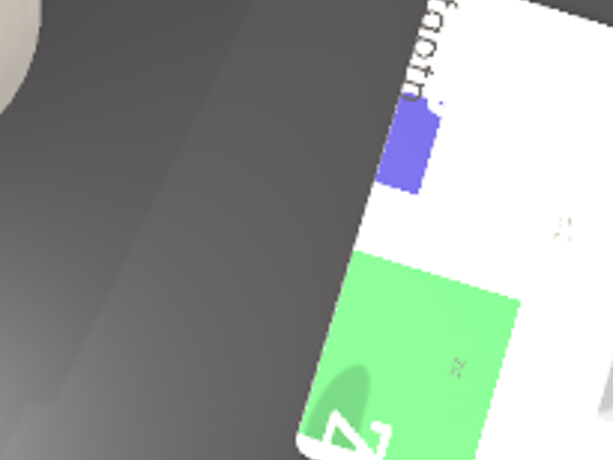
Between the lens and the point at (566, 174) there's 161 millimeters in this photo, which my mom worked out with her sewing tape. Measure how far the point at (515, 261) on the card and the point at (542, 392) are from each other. 27 millimeters.
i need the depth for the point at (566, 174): 161 millimeters.
